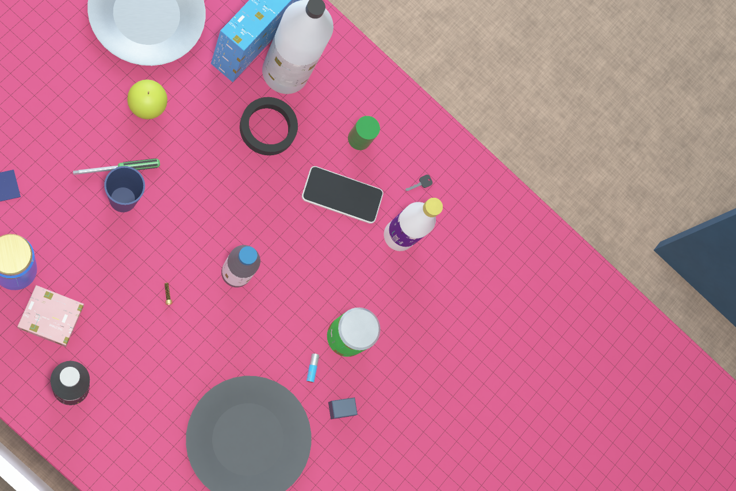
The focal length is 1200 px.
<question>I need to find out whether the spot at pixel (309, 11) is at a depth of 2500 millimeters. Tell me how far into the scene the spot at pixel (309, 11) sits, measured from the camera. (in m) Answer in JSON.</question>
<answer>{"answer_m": 1.93}</answer>
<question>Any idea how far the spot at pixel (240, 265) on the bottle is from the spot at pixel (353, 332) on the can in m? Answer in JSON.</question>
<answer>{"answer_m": 0.23}</answer>
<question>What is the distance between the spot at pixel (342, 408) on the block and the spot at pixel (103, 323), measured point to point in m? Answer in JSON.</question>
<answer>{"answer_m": 0.44}</answer>
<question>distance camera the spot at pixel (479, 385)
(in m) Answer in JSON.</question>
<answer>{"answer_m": 2.2}</answer>
